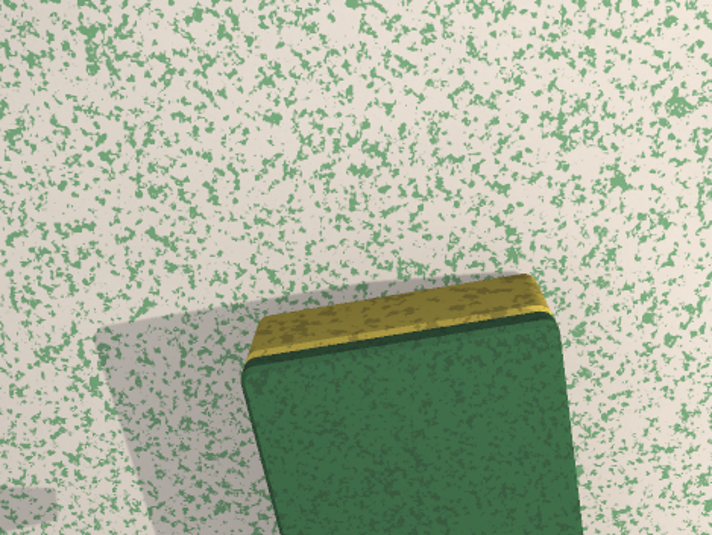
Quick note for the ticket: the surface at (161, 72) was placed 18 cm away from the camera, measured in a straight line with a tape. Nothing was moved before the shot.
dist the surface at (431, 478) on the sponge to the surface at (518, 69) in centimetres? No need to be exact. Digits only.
9
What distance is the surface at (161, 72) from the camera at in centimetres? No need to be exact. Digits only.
18
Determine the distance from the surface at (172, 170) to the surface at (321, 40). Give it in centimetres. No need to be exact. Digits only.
4
